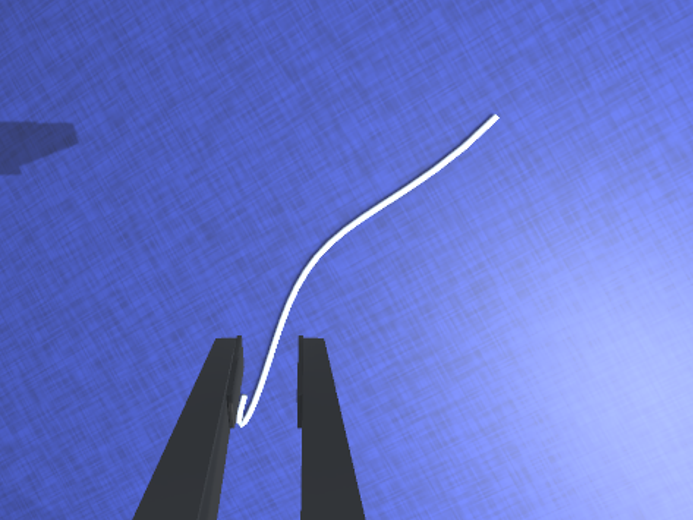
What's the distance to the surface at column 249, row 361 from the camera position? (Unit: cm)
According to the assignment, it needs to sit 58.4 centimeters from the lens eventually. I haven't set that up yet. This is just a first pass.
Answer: Approximately 41.9 centimeters.
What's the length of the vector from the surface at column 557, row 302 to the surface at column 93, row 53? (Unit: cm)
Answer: Approximately 38.9 centimeters.
